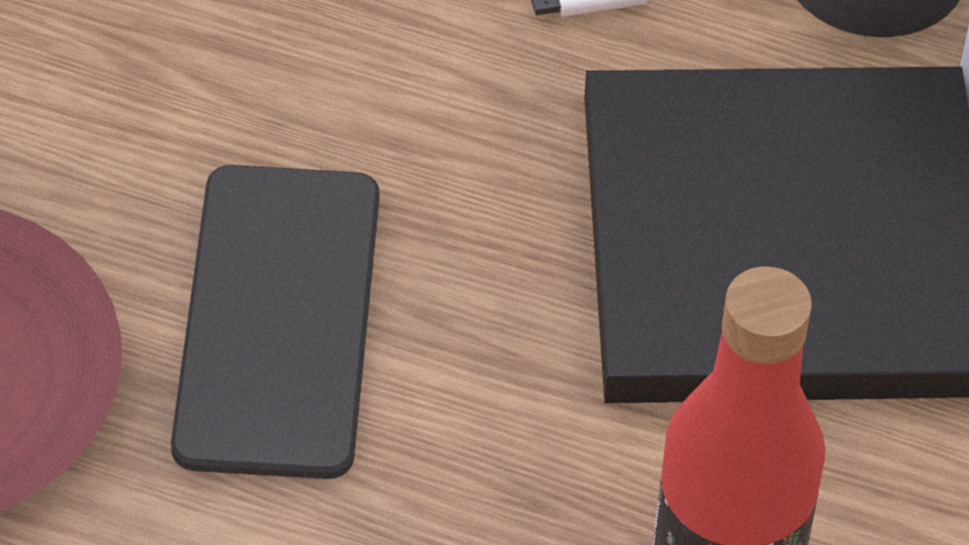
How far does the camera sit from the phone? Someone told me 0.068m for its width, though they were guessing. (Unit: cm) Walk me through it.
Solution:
Actual size ≈ 7.7 cm
Opposite edges: (188, 313), (366, 330)
Size in the image = √((366 − 188)² + (330 − 313)²) = 179 px
Focal length ≈ 3230 px
Distance from the camera = focal length × actual size / size in the image = 3230 × 7.7 / 179 = 138.9 cm
